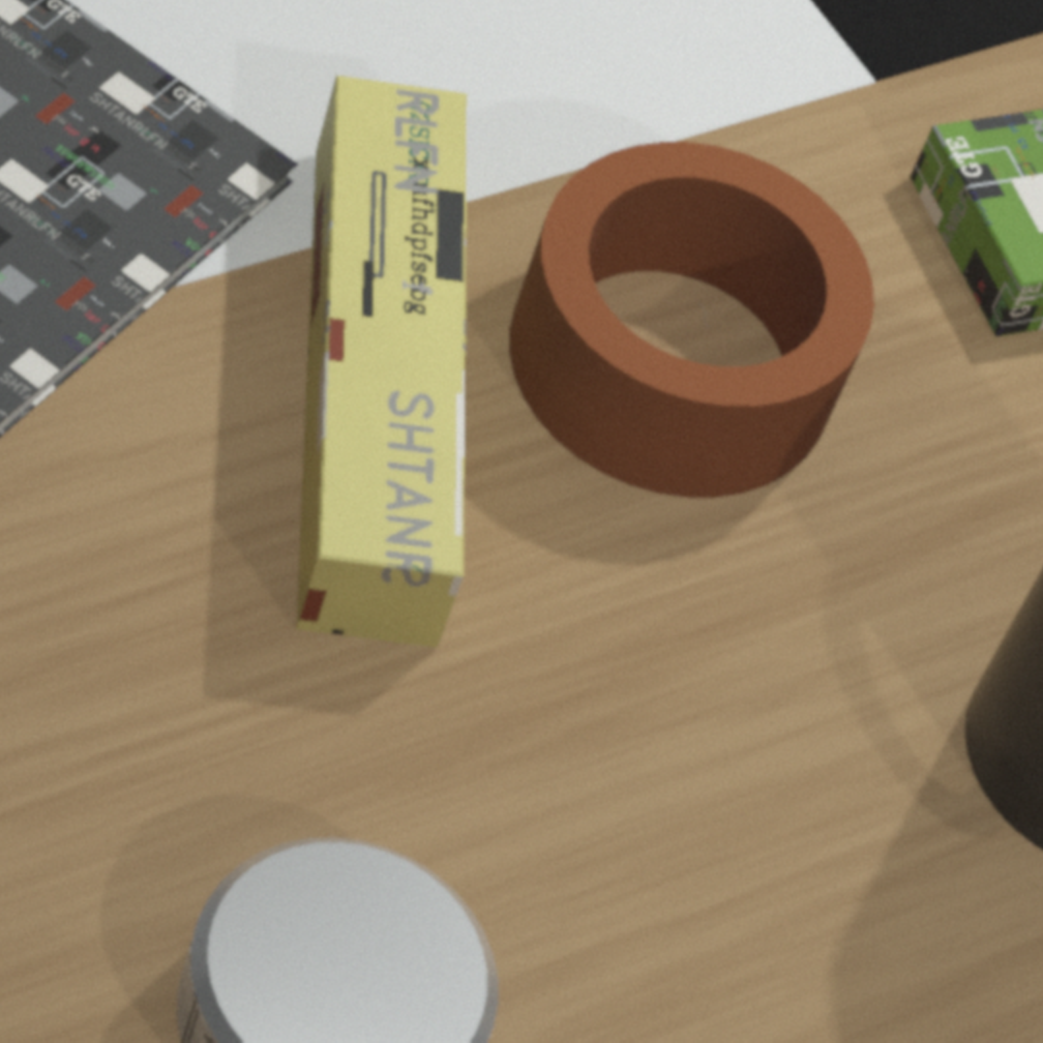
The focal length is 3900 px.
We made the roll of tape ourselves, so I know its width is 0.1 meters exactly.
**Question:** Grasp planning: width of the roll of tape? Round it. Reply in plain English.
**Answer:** The width across the roll of tape works out to 0.1 meters.

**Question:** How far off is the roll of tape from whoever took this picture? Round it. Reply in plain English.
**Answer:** The depth at the roll of tape is 1.2 meters.

